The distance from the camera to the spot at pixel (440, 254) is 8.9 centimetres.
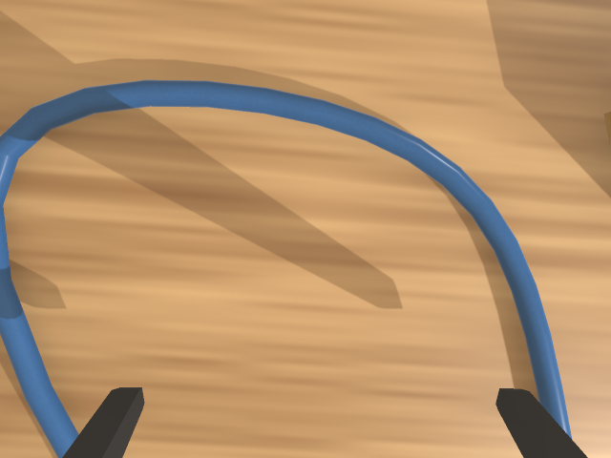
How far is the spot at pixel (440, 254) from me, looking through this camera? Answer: In camera coordinates, the spot at pixel (440, 254) has a depth of 8.9 centimetres.
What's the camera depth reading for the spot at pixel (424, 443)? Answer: The camera is separated from the spot at pixel (424, 443) by 9.2 centimetres.
